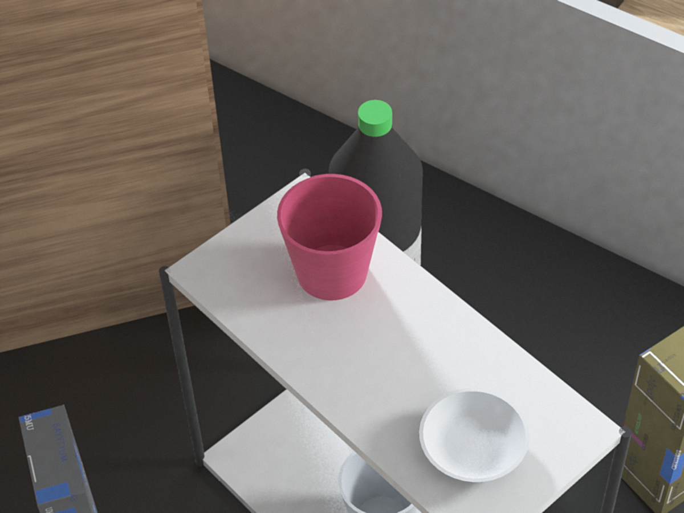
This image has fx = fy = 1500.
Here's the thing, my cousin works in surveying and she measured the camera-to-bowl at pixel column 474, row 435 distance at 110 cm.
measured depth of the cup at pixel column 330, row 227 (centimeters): 120.3
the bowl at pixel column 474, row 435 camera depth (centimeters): 110
